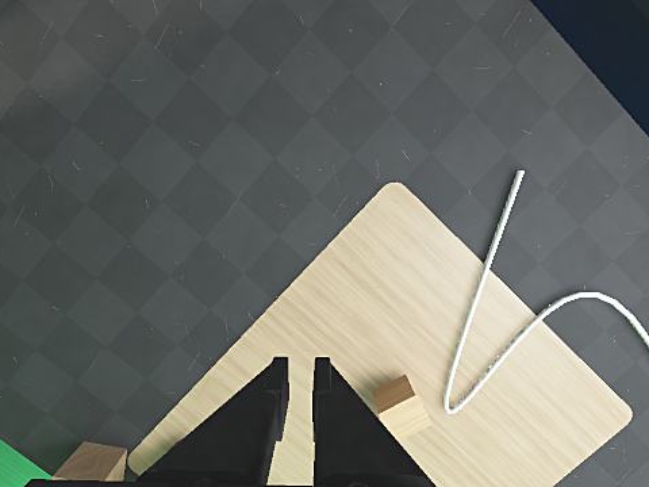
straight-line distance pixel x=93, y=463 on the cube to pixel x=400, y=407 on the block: 0.314 meters
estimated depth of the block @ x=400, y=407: 0.32 meters
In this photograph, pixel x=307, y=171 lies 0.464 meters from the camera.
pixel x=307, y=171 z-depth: 0.464 meters
